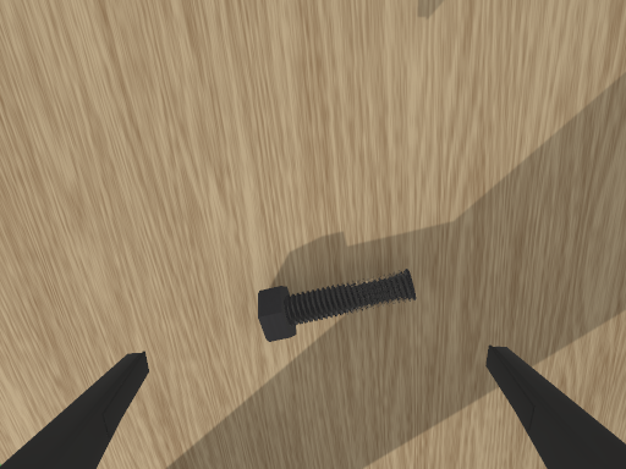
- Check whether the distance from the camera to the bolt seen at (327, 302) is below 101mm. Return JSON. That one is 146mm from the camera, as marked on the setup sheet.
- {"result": false}
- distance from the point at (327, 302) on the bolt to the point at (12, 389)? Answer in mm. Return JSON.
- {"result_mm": 161}
